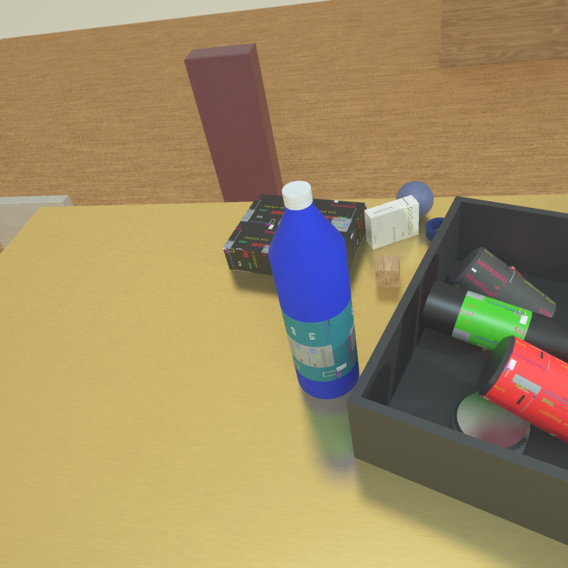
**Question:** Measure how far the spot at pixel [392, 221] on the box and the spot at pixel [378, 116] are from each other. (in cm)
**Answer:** 235.4 cm.

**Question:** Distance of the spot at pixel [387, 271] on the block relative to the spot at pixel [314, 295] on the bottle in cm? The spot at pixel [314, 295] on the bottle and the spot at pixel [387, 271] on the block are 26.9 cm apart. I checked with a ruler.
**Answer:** 26.9 cm.

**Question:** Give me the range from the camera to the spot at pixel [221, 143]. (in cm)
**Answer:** 220.2 cm.

